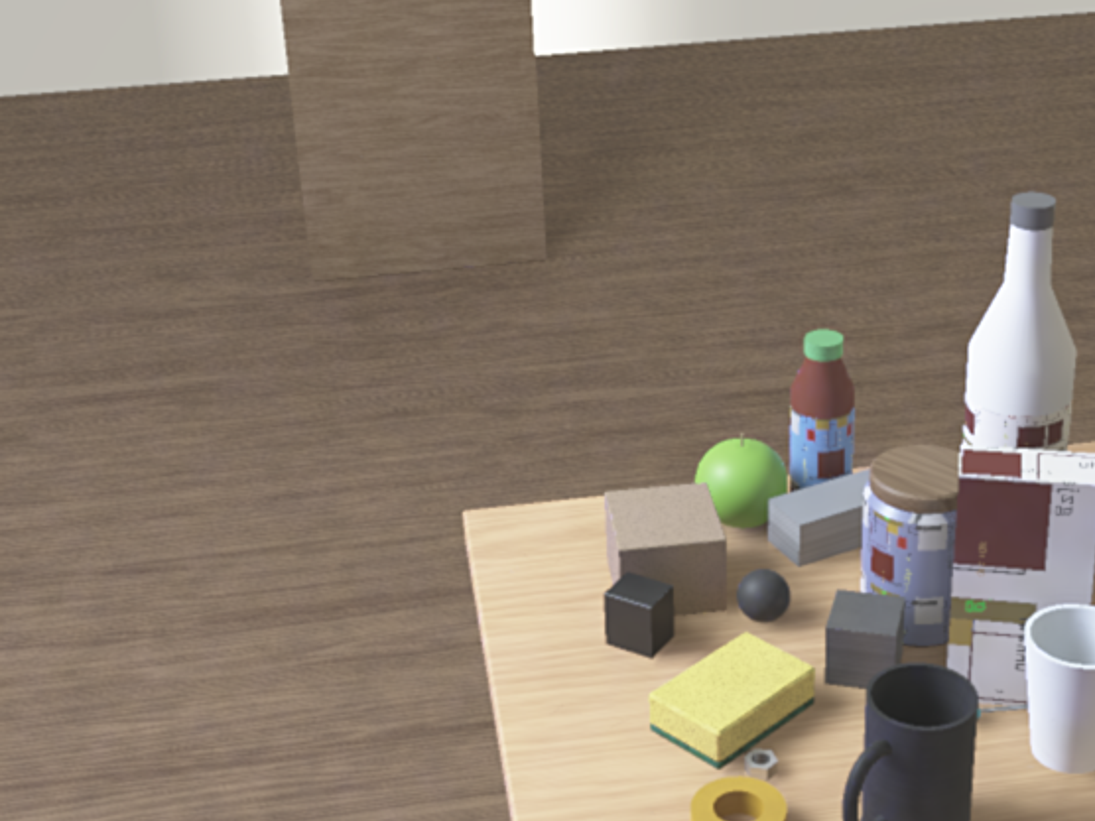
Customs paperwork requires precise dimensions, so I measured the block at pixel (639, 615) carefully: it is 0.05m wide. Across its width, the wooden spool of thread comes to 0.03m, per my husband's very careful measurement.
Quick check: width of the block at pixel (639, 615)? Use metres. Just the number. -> 0.05
